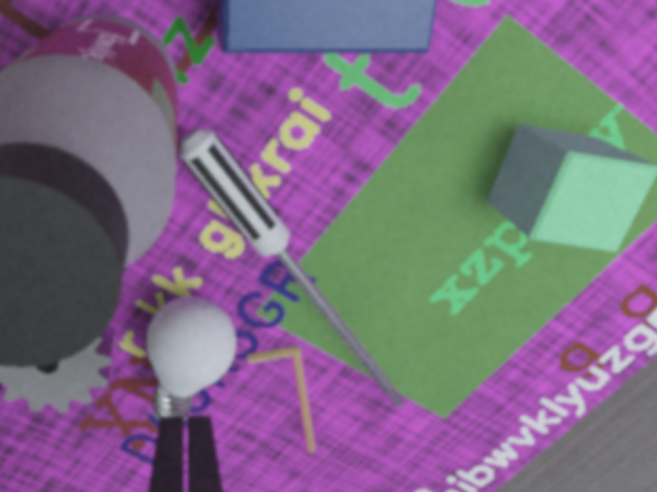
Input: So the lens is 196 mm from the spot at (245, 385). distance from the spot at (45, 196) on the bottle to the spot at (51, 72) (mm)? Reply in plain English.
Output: It comes to 28 mm.
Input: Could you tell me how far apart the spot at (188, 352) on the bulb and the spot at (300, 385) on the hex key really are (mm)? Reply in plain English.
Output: It comes to 53 mm.
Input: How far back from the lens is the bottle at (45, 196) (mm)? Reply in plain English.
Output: It's 57 mm away.
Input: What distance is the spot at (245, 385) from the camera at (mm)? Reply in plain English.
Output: The answer is 196 mm.
